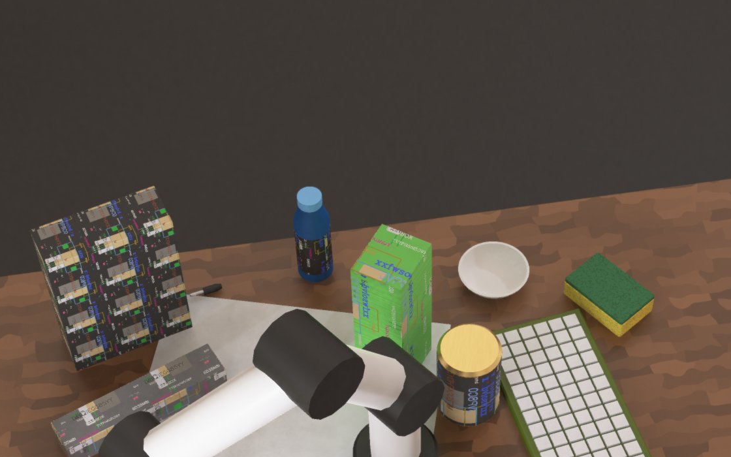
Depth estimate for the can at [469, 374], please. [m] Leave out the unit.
1.79
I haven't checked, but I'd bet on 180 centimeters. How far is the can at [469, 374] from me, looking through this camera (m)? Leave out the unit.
1.79
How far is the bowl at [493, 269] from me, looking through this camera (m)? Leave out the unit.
2.01
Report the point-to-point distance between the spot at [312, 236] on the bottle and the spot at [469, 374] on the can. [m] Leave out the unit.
0.28
